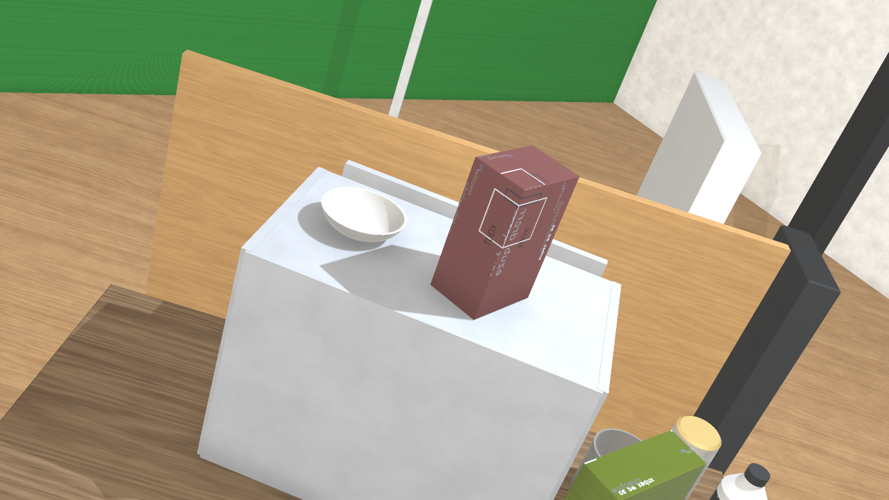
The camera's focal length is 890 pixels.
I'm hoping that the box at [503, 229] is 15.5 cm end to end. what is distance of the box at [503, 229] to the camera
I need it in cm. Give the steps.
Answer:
True span ≈ 19.3 cm
Opposite edges: (465, 313), (535, 147)
Span in pixels = √((535 − 465)² + (313 − 147)²) = 180 px
Distance from the camera = focal length × true span / span in pixels = 890 × 19.3 / 180 = 95.4 cm
